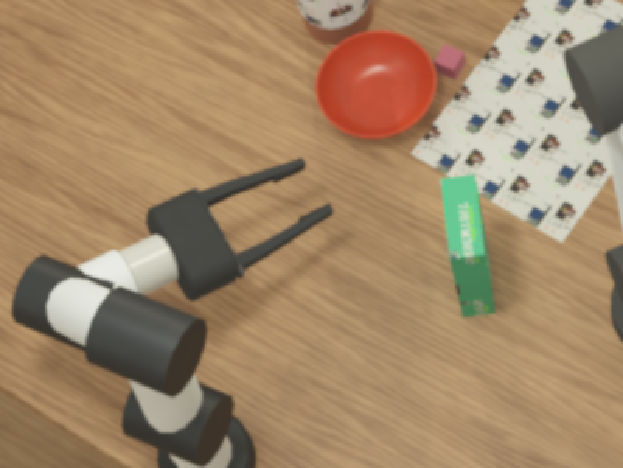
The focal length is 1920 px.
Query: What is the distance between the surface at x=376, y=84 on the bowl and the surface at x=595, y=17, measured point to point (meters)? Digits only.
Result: 0.27
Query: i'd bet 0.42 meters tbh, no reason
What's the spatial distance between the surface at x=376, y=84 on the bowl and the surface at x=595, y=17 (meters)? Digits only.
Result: 0.27
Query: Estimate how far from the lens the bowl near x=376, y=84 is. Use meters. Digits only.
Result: 2.29
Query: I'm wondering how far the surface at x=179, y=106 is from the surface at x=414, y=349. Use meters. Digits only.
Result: 0.43
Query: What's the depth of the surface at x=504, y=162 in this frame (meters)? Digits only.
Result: 2.23
